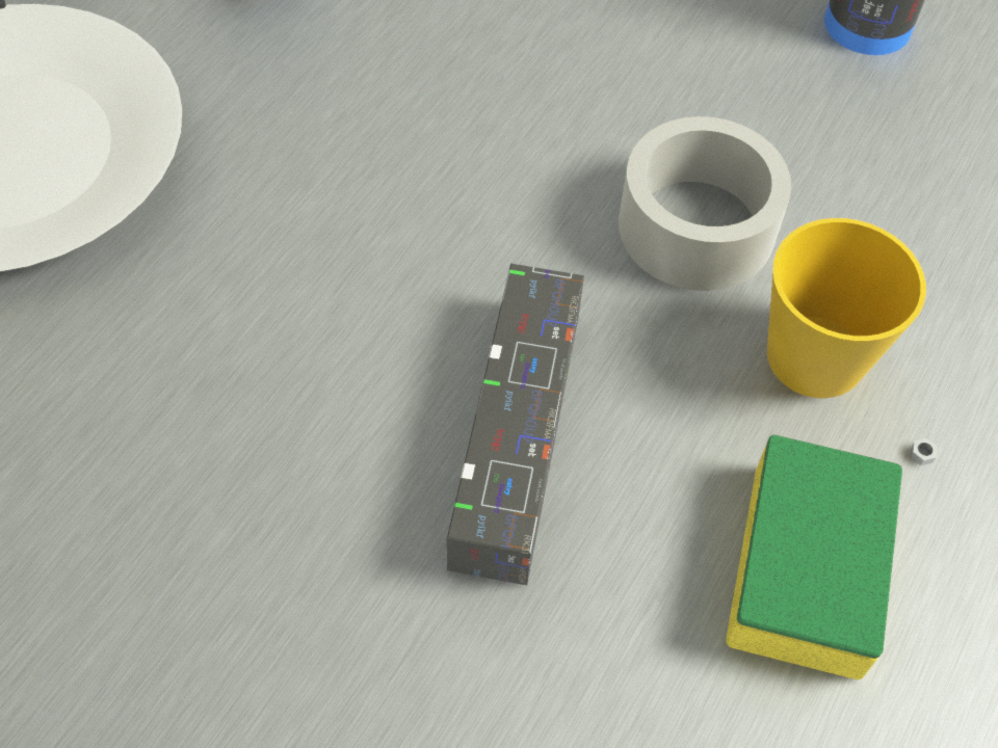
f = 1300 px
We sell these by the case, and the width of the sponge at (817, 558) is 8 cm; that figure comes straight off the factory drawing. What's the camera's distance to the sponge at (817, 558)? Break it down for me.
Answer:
True span: about 8.0 cm (from the question)
Edges: (743, 544), (891, 570)
Apparent span = sqrt((891 - 743)^2 + (570 - 544)^2) = 150 px
Distance = focal length * true span / apparent span = 1300 * 8.0 / 150 = 69.3 cm
